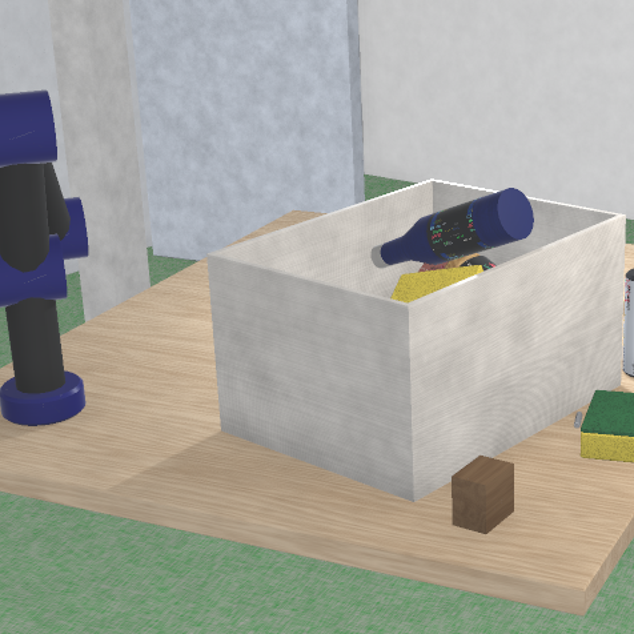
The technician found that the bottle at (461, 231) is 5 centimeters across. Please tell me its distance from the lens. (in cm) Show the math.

True span = 5.0 cm (given)
Endpoints: (443, 209), (459, 257)
Apparent span = sqrt((459 - 443)^2 + (257 - 209)^2) = 51 px
Focal length ≈ 1440 px
Distance = focal length * true span / apparent span = 1440 * 5.0 / 51 = 141.2 cm
